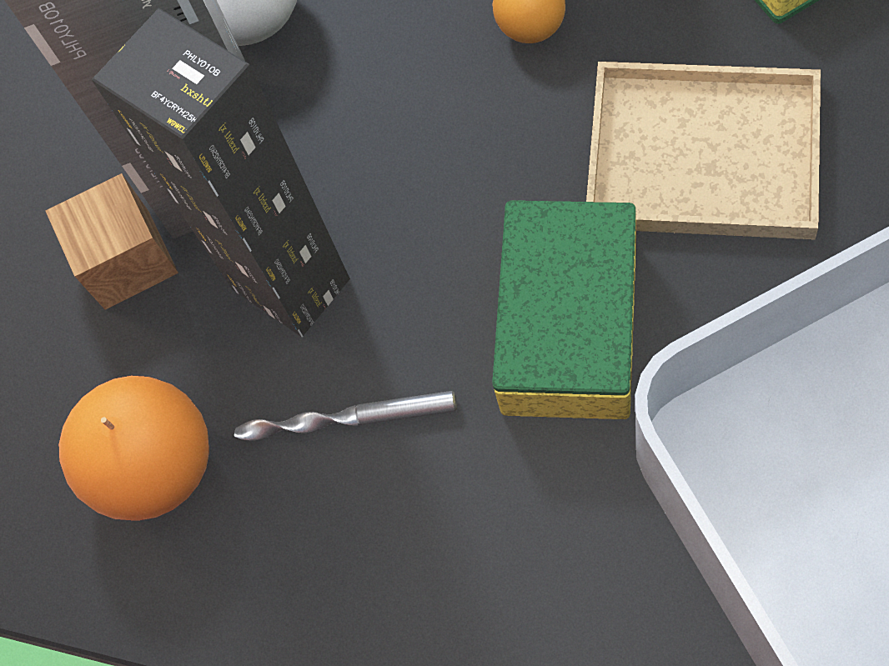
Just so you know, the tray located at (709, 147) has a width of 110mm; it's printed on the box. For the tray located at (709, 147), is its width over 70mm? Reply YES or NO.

YES

